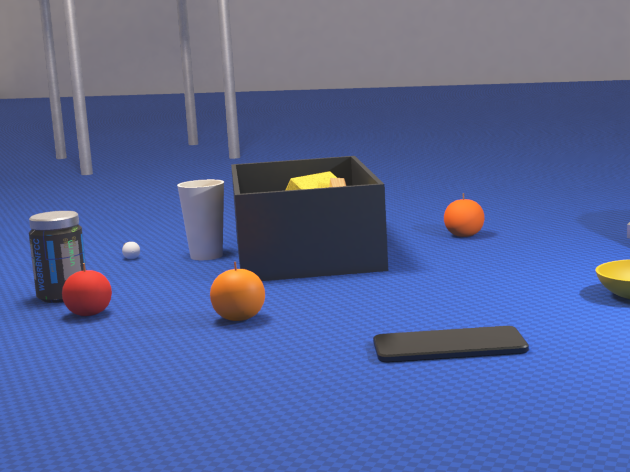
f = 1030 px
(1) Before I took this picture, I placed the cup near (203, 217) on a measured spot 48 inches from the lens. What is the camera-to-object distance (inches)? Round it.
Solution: 48
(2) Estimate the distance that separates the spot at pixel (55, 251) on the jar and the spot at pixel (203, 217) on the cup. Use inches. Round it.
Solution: 8
